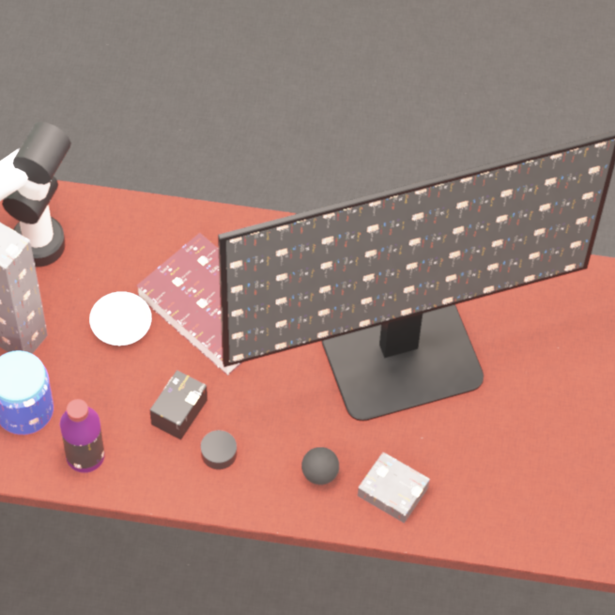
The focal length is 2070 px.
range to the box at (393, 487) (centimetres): 304
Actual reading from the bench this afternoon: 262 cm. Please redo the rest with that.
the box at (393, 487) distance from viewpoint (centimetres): 262
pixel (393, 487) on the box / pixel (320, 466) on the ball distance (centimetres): 10
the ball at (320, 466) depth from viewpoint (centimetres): 261
